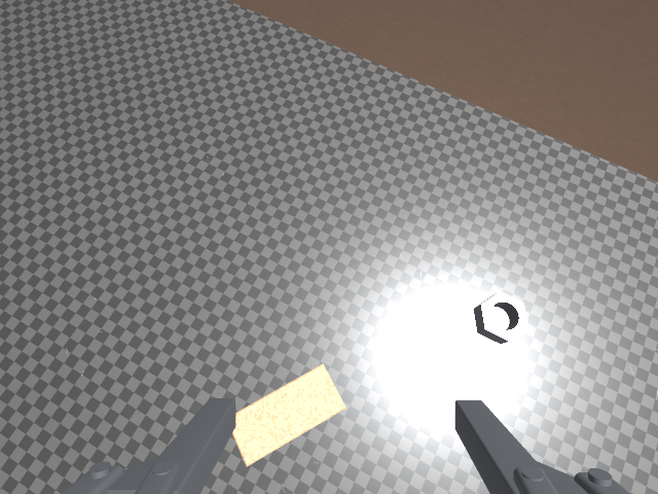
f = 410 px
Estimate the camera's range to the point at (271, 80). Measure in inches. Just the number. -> 15.5
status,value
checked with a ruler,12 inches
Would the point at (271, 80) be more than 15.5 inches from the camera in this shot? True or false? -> False.
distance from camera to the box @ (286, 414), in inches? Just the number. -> 6.9
